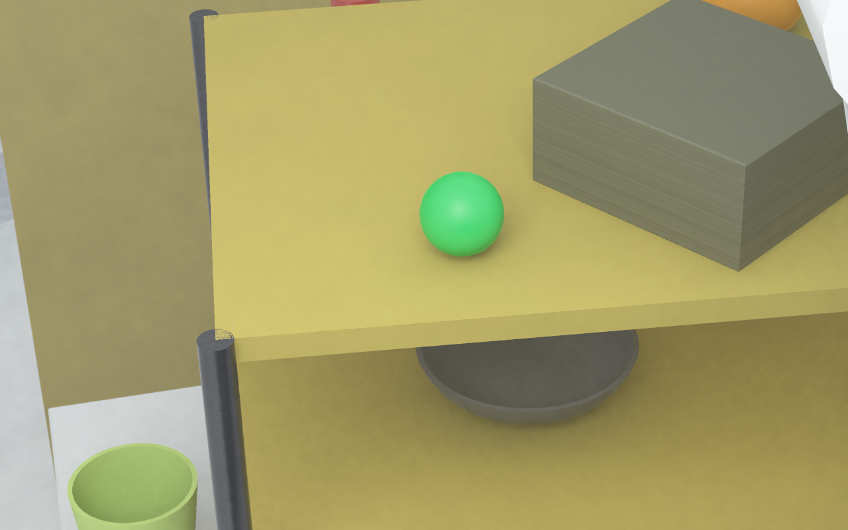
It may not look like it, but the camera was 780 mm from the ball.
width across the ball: 31 mm.
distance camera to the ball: 780 mm.
